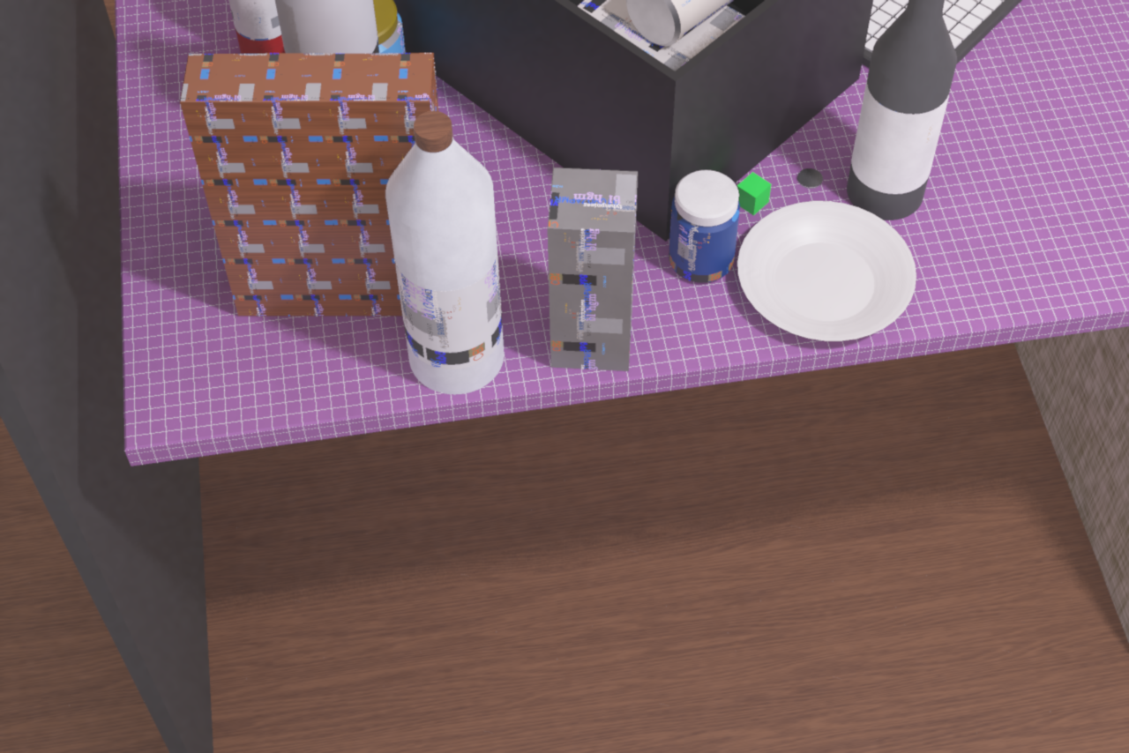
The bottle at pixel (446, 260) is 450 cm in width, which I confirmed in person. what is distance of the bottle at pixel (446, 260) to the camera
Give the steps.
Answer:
450 cm can't be right, so I'll go by the picture.
Physical size ~ 8.5 cm
Edges: (394, 256), (496, 248)
Size in the image = sqrt((496 - 394)**2 + (256 - 248)**2) = 102 px
Focal length ~ 1740 px
Distance from the camera = focal length * physical size / size in the image = 1740 * 8.5 / 102 = 145.0 cm
